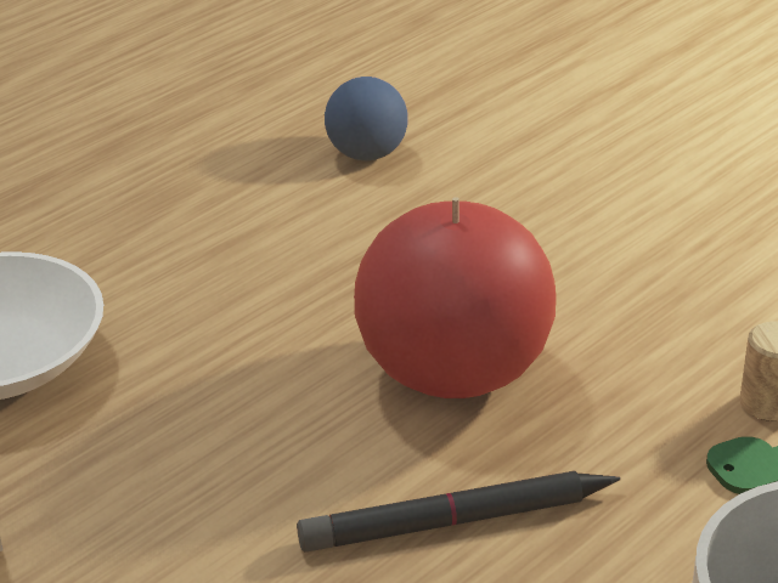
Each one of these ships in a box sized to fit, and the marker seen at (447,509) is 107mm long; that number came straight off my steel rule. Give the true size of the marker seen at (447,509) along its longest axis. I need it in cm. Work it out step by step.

Actual size = 10.7 cm (from the question)
So the length is 10.7 cm.
